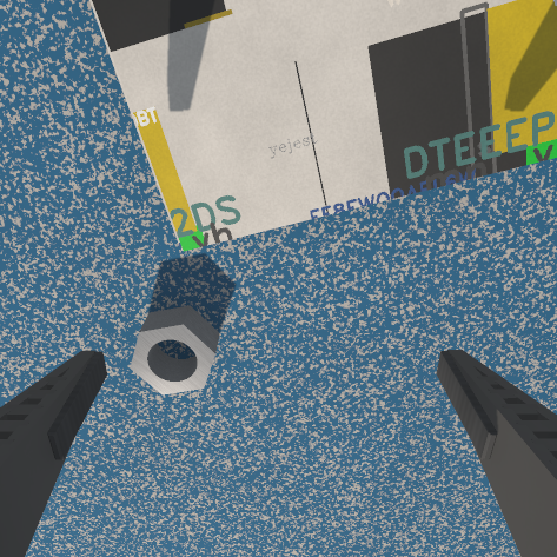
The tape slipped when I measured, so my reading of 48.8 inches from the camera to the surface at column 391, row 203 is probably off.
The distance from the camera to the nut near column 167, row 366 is 7.8 inches.
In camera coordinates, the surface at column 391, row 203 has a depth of 7 inches.
